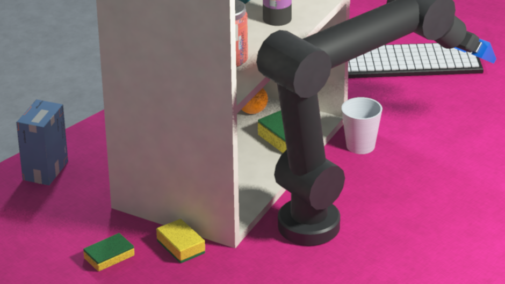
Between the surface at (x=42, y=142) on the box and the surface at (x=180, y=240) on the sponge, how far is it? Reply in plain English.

The distance is about 0.39 m.

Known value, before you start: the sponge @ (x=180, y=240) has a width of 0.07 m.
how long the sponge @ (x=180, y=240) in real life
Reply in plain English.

0.1 m end to end.

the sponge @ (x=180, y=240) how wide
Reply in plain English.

It's 0.07 m, as stated.

